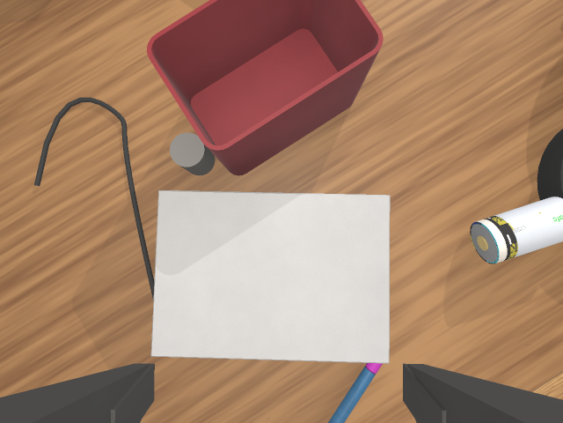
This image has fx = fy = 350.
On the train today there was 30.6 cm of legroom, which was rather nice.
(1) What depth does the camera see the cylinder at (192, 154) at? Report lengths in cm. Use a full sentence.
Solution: The camera is separated from the cylinder at (192, 154) by 24.7 centimeters.
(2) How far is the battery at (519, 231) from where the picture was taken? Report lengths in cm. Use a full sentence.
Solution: The depth of the battery at (519, 231) is 24.4 centimeters.
